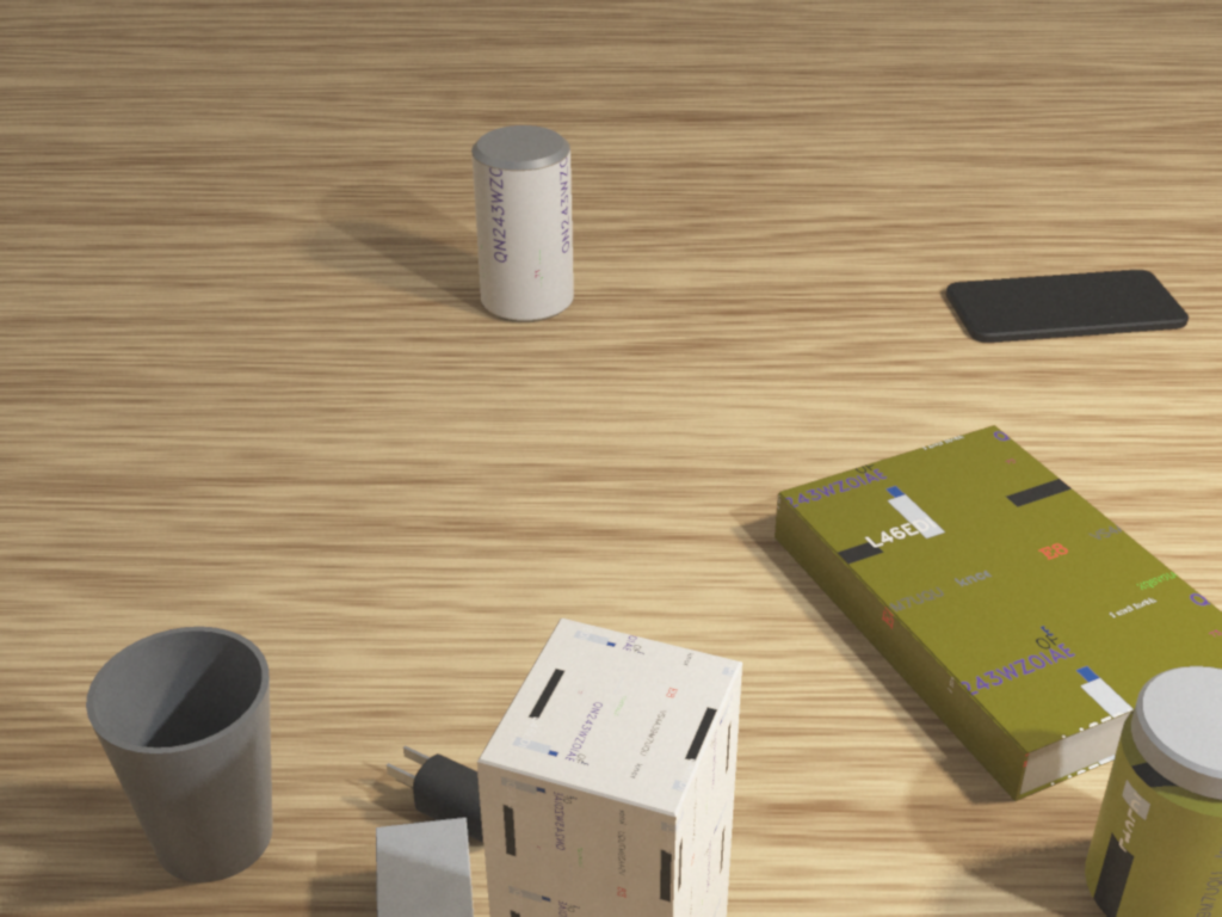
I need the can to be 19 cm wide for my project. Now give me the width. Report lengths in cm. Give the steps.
Depth ≈ 102.7 cm
Edges: (476, 225), (570, 222)
Size in pixels = √((570 - 476)² + (225 - 222)²) = 94 px
Focal length ≈ 1510 px
True size = depth · size in pixels / focal length = 102.7 · 94 / 1510 = 6.4 cm
